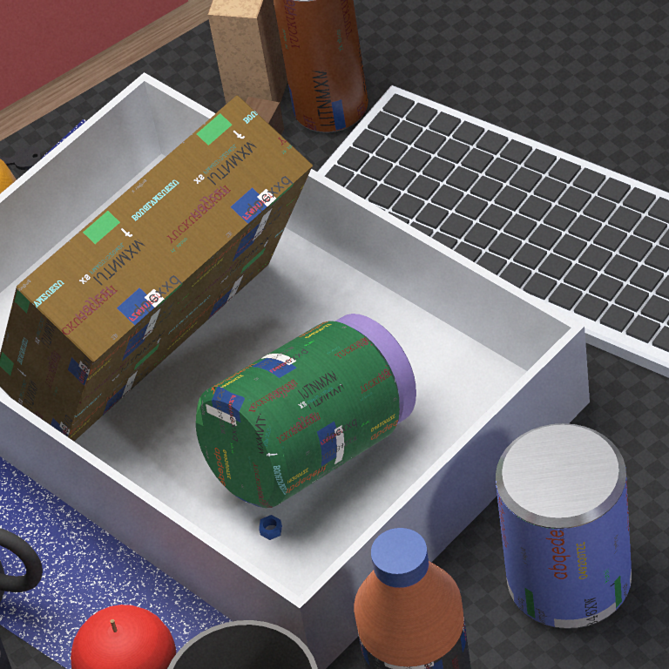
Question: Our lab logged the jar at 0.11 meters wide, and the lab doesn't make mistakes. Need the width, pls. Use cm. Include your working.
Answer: Physical size = 11.0 cm (as stated)
Answer: 11.0 cm
